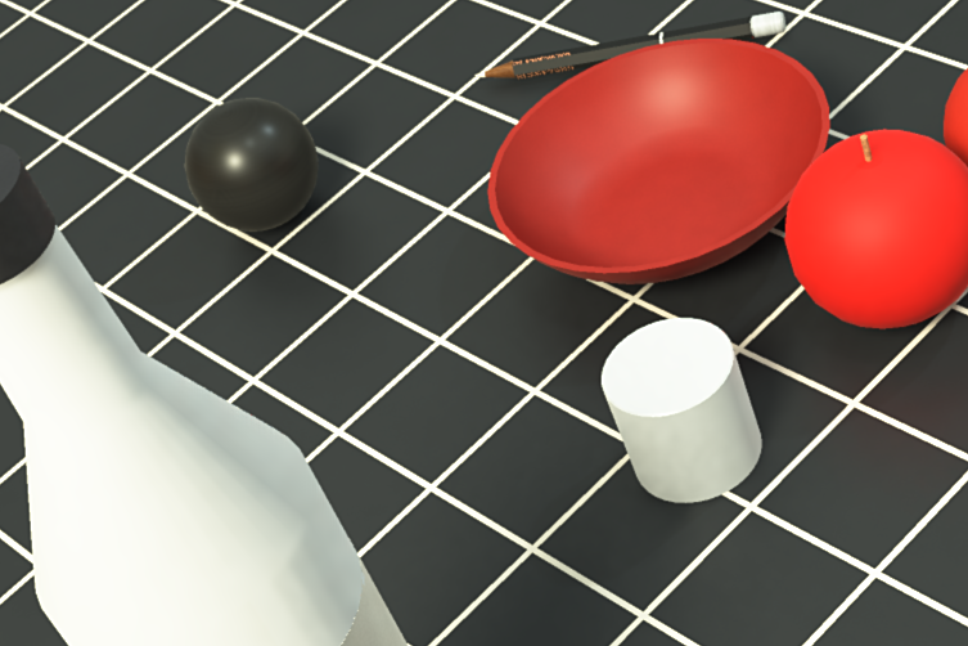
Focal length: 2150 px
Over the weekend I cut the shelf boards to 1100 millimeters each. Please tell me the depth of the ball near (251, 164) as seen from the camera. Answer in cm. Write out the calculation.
Real size: about 5.5 cm
Edge pixels: (204, 117), (298, 211)
Size in pixels = sqrt((298 - 204)^2 + (211 - 117)^2) = 133 px
Depth = focal length * real size / size in pixels = 2150 * 5.5 / 133 = 88.9 cm
